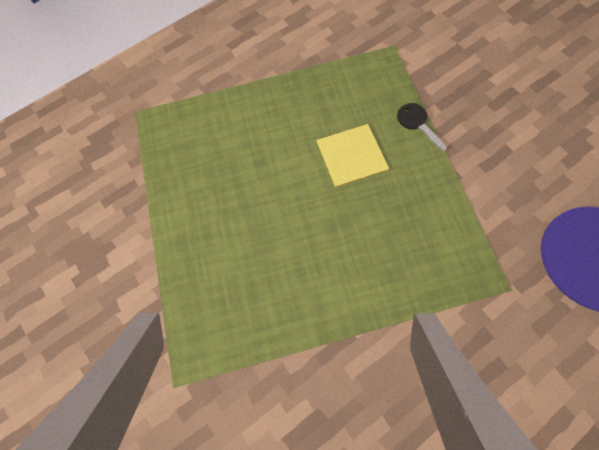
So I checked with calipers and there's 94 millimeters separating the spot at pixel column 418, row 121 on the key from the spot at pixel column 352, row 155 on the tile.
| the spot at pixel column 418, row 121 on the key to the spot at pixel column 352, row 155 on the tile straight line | 94 millimeters. |
